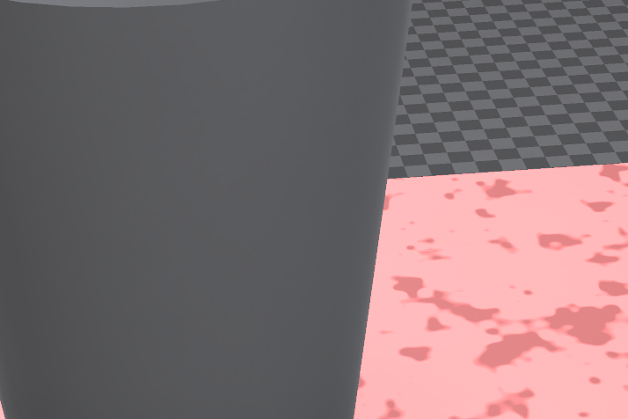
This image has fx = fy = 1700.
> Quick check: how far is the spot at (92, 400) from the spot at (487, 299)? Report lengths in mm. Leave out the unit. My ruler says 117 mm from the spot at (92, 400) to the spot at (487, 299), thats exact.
117
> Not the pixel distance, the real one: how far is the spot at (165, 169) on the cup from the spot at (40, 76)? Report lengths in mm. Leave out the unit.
21
